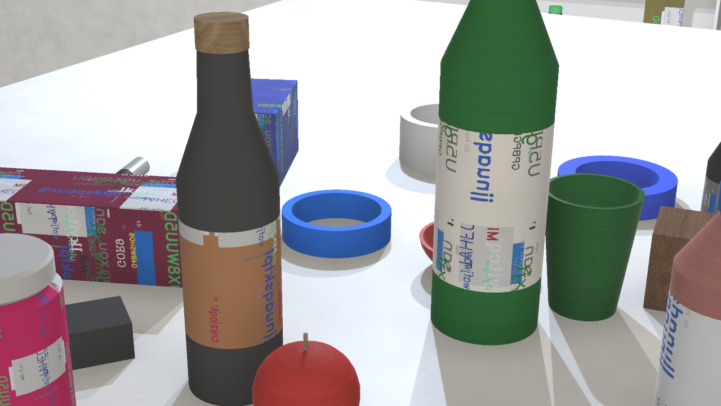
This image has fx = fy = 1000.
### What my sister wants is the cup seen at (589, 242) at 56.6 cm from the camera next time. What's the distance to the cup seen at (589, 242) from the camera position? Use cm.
68.5

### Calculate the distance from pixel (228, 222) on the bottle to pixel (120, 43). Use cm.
313

